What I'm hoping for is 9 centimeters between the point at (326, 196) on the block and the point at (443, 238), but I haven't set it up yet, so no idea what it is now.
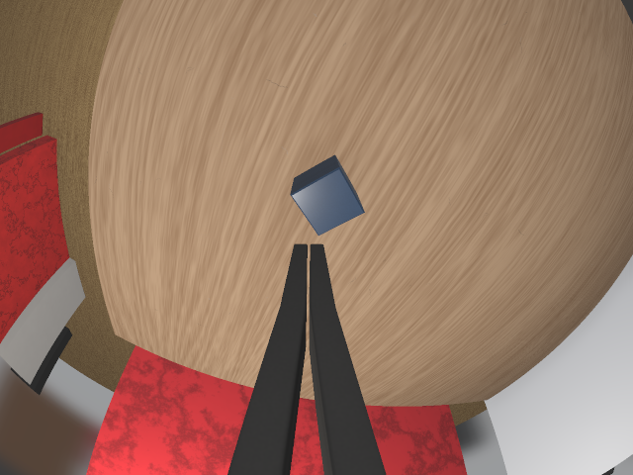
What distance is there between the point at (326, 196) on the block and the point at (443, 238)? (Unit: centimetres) 12 centimeters.
